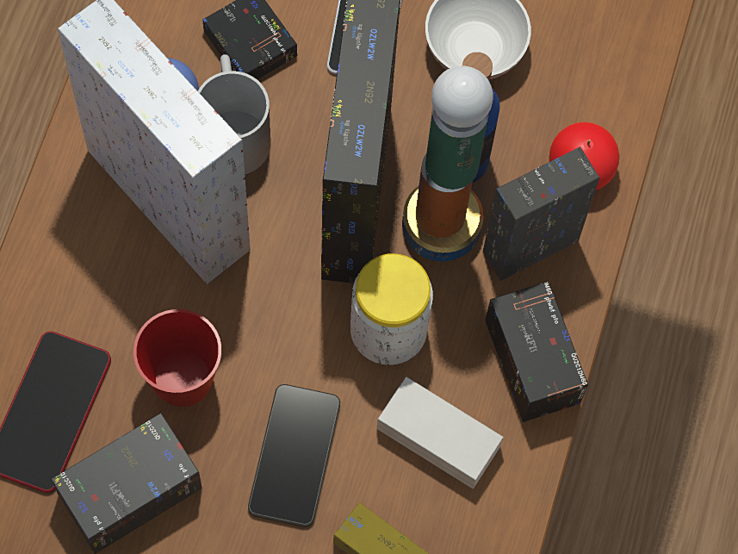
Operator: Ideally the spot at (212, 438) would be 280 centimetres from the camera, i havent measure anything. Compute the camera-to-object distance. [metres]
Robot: About 2.16 meters
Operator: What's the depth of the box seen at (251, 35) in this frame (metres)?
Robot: About 2.28 meters
